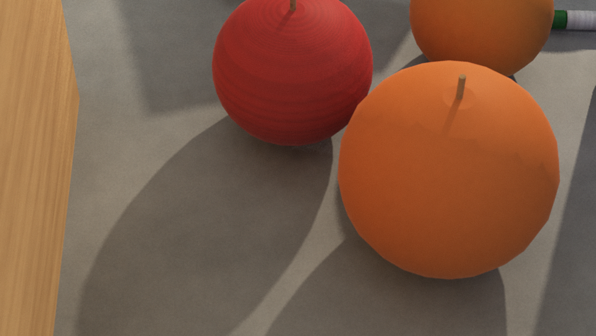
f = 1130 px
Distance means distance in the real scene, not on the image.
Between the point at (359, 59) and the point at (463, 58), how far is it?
~5.5 cm

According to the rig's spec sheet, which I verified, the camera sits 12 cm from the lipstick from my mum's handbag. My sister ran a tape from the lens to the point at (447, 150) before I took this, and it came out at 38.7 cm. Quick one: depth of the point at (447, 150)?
38.7 cm

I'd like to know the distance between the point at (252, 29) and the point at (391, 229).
~10.4 cm

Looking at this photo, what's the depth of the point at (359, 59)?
~45.3 cm

